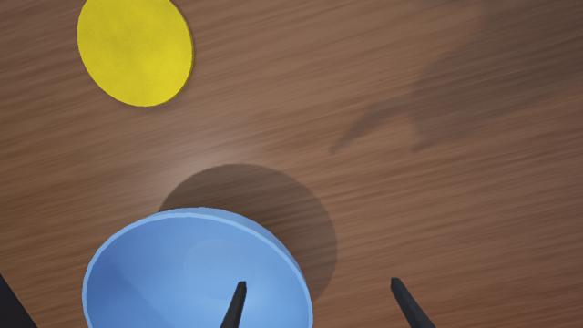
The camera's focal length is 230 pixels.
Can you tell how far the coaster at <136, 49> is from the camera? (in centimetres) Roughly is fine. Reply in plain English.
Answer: Along the camera's viewing axis, the coaster at <136, 49> is 18 centimeters out.
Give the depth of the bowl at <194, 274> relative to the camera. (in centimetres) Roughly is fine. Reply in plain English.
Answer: The z-distance from the camera to the bowl at <194, 274> is 23 centimeters.
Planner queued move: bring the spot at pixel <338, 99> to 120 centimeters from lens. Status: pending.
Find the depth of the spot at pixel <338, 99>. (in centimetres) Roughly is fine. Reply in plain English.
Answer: The z-distance from the camera to the spot at pixel <338, 99> is 19 centimeters.
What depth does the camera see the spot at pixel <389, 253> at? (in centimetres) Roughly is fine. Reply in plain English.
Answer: Relative to the camera, the spot at pixel <389, 253> sits at a depth of 22 centimeters.
